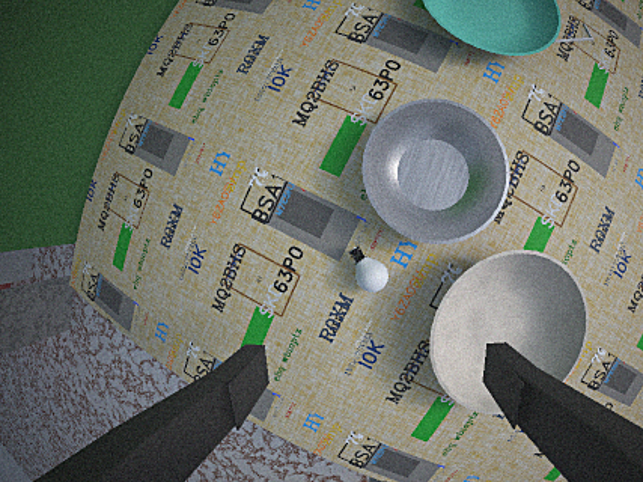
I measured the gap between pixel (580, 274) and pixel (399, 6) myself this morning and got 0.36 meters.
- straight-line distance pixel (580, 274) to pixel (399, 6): 0.36 meters
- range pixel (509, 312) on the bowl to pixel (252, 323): 0.274 meters
